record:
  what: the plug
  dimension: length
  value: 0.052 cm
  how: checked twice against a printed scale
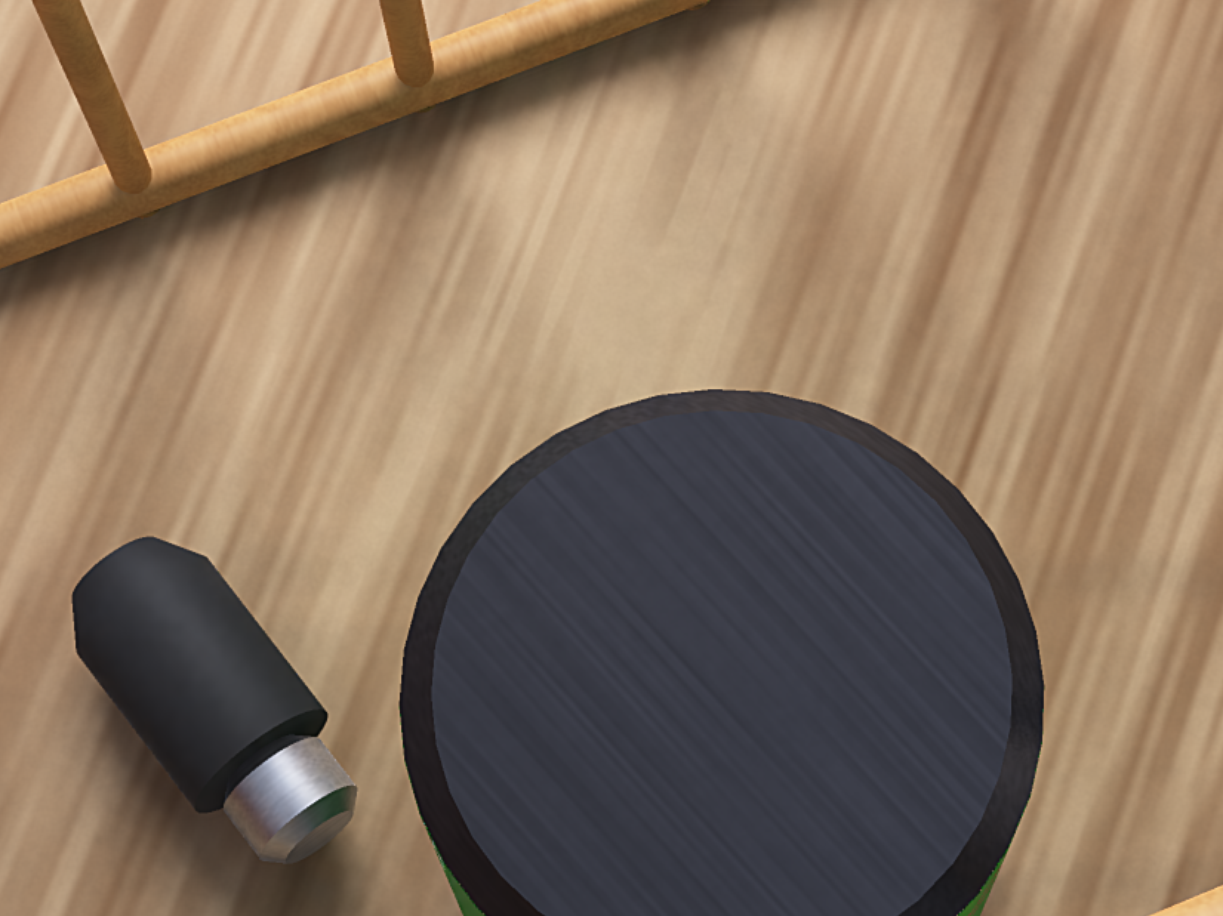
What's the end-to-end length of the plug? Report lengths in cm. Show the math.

0.052 cm can't be right, so I'll go by the picture.
Distance ~ 47.4 cm
Edges: (105, 558), (325, 844)
Apparent size = sqrt((325 - 105)**2 + (844 - 558)**2) = 361 px
Focal length ~ 3340 px
True size = distance * apparent size / focal length = 47.4 * 361 / 3340 = 5.1 cm
